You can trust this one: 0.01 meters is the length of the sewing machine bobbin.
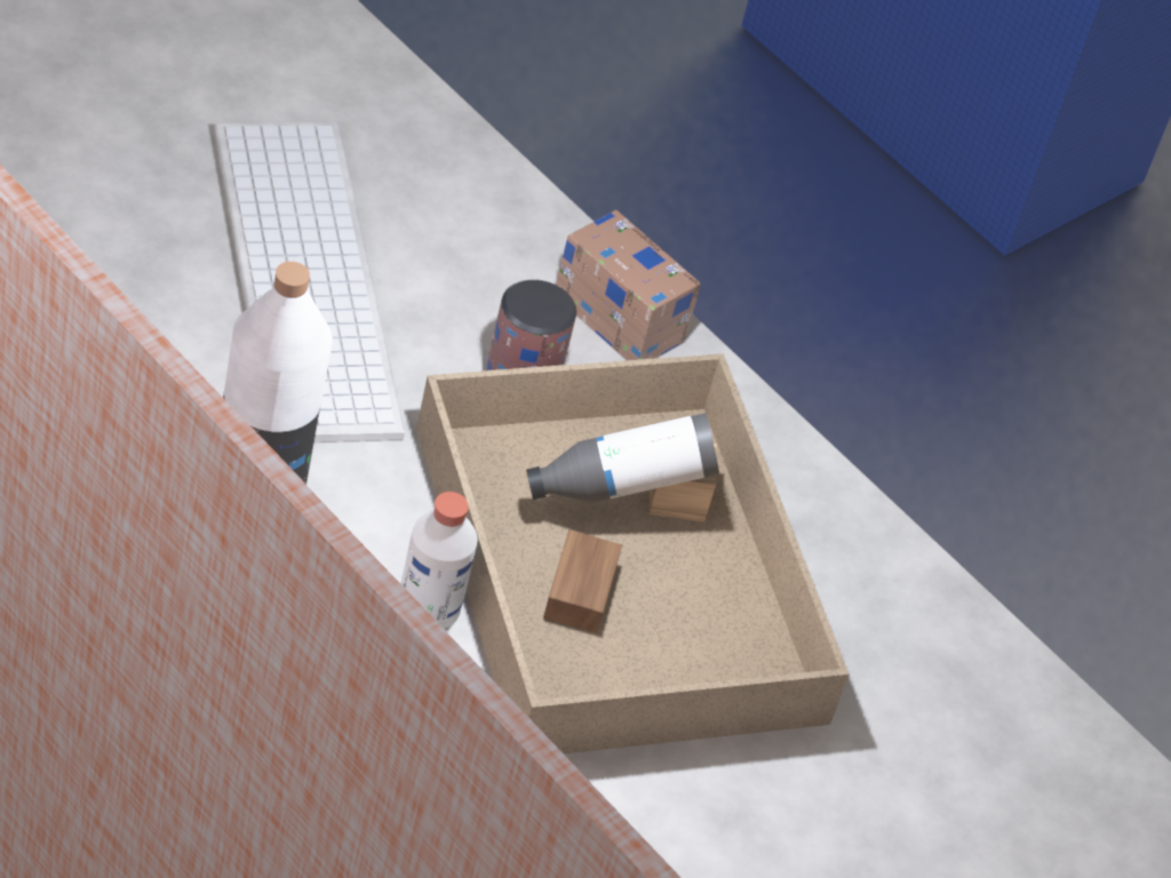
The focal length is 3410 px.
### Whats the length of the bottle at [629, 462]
0.18 meters

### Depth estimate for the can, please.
3.25 meters

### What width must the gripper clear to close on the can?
0.07 meters

